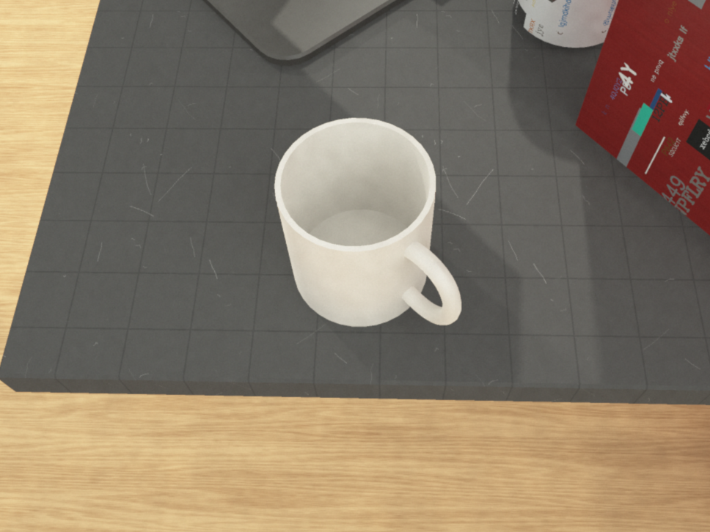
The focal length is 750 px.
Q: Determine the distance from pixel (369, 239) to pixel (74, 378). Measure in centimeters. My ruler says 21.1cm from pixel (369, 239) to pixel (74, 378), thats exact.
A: 21.1cm, going by the figure you gave.
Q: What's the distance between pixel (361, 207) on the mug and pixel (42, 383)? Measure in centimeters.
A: 24.1cm
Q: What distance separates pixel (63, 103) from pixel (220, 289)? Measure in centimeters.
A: I get 112.7cm.
